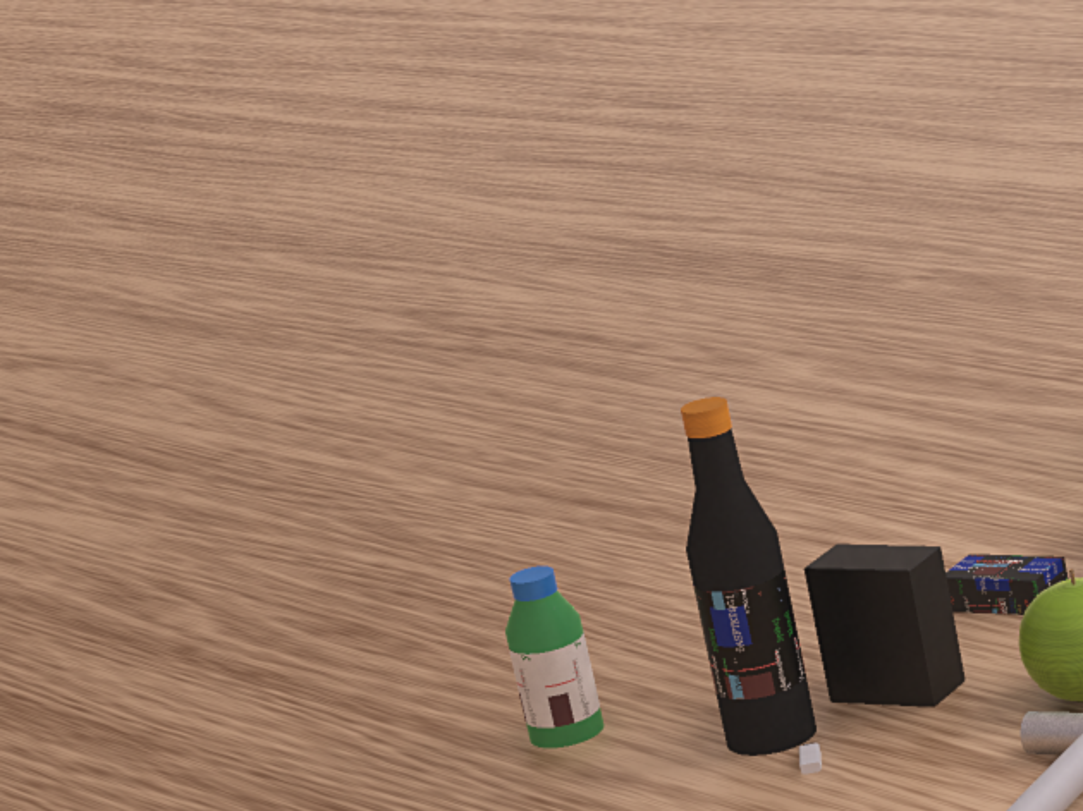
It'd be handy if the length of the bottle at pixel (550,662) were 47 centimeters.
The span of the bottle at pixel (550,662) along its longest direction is 12 centimeters.
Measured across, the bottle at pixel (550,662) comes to 5 centimeters.
